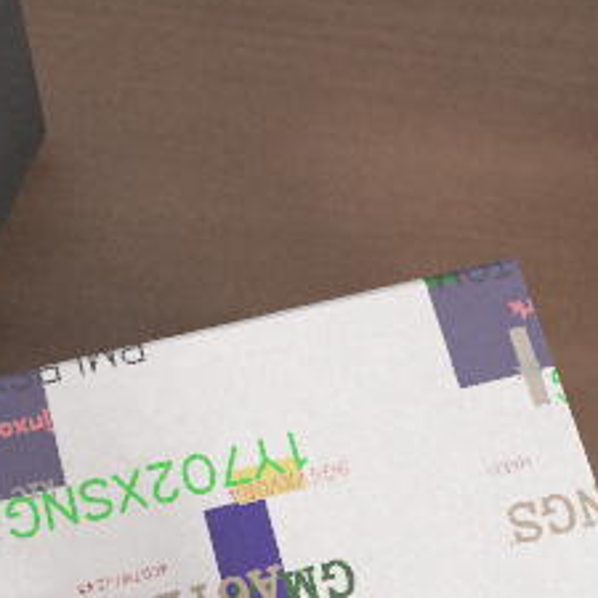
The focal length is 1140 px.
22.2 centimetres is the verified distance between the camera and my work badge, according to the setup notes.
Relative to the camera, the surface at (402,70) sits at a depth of 20.6 centimetres.
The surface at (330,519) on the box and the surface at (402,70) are 9.9 centimetres apart.
